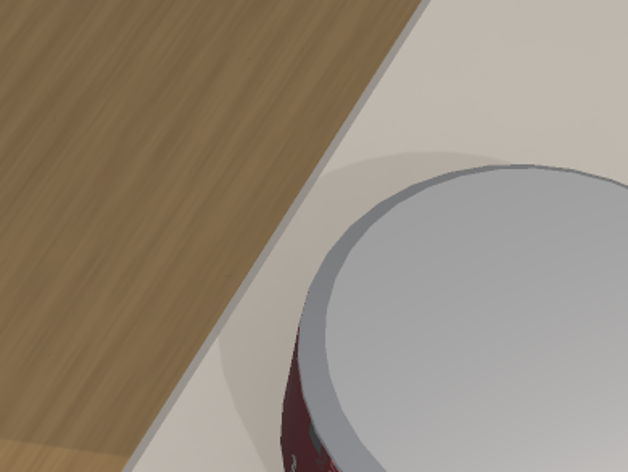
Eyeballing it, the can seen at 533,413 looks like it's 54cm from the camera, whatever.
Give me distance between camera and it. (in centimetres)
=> Roughly 56cm from the viewpoint.
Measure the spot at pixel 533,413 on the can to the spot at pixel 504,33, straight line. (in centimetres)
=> Around 11.7cm.
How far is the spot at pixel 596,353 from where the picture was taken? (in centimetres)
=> Its depth is about 56.9cm.
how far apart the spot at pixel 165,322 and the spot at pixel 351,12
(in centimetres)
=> The distance is about 22.1cm.
